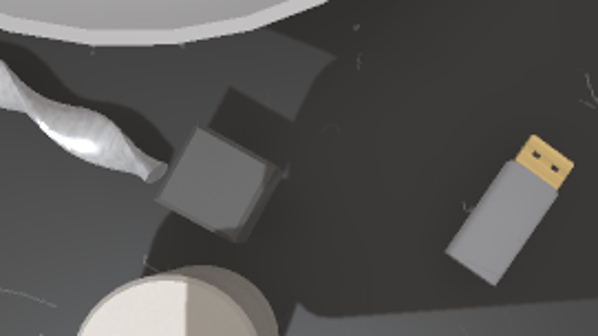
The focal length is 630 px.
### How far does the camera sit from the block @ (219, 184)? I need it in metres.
roughly 0.155 metres

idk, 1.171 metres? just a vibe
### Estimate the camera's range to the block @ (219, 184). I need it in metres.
roughly 0.155 metres

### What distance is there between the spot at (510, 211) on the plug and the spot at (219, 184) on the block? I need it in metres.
roughly 0.075 metres

